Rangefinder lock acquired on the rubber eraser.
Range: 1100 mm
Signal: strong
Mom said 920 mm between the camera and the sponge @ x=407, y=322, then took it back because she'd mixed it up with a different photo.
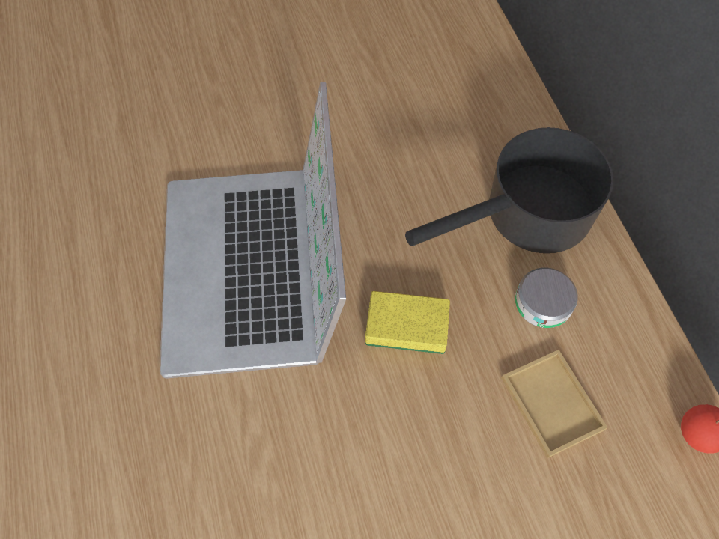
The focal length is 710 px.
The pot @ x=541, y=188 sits 1144 mm from the camera.
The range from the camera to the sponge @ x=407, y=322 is 1009 mm.
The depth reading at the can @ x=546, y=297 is 1019 mm.
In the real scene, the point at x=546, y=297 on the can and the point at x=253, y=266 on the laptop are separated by 433 mm, point to point.
